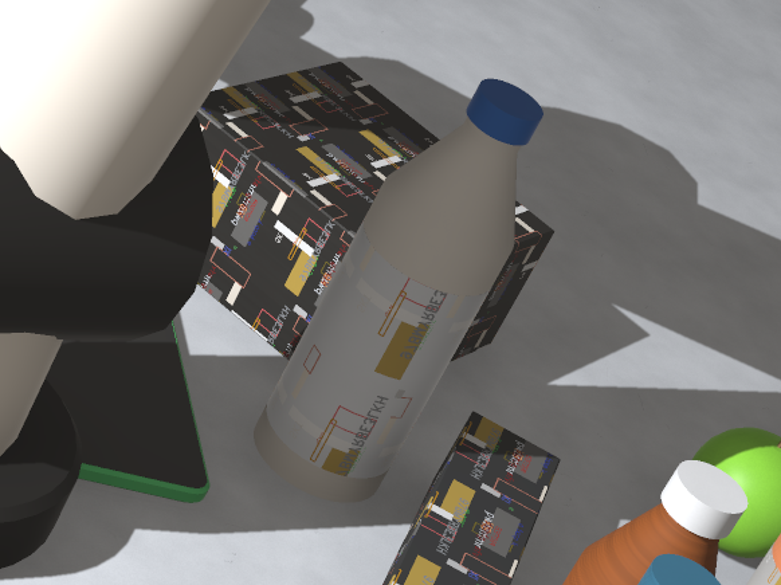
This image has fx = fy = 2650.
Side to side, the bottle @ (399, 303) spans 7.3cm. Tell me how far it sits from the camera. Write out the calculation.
Physical size = 7.3 cm (as stated)
Edges: (345, 254), (471, 321)
Size in the image = sqrt((471 - 345)^2 + (321 - 254)^2) = 143 px
Distance = focal length * physical size / size in the image = 2650 * 7.3 / 143 = 135.3 cm
